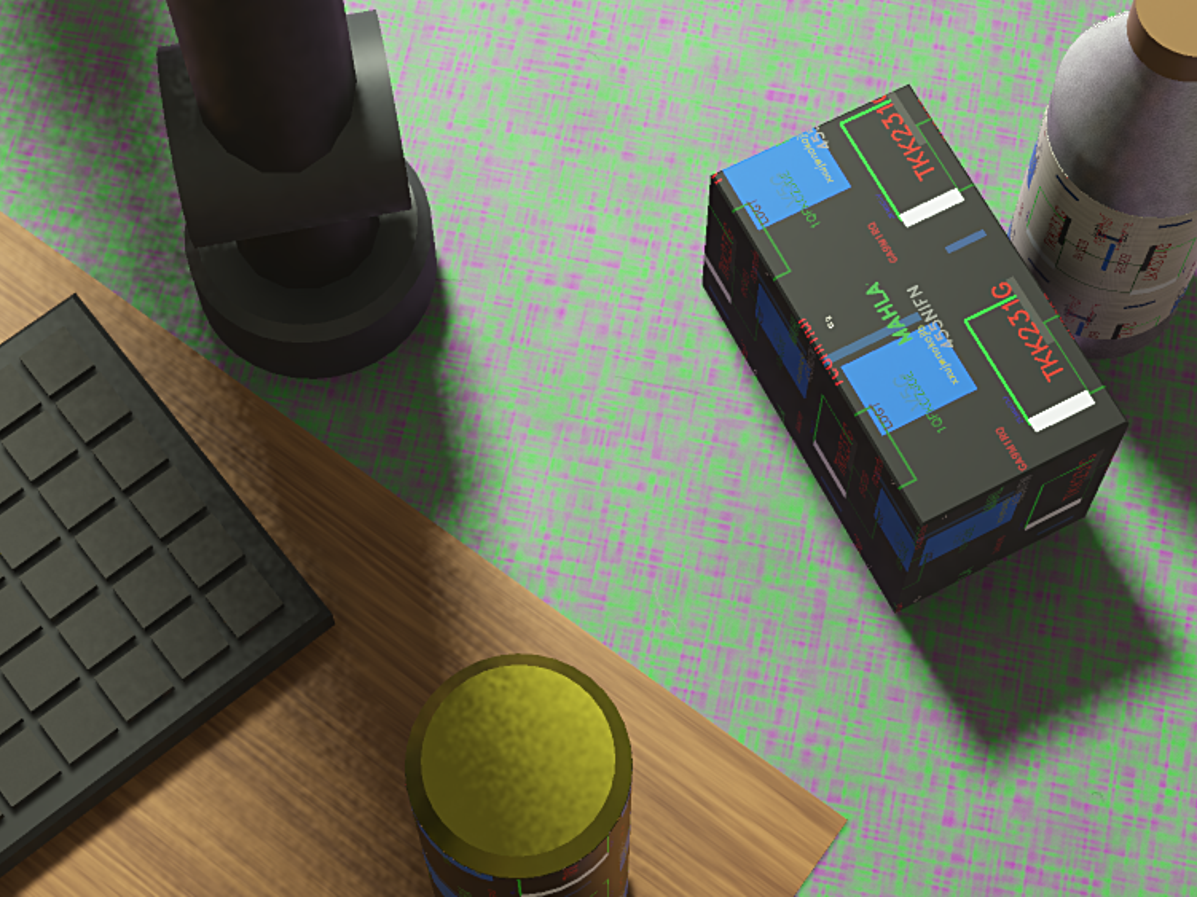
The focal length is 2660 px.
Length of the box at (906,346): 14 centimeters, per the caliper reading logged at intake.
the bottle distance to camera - 72.2 centimeters
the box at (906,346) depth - 75 centimeters
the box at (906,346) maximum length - 14 centimeters
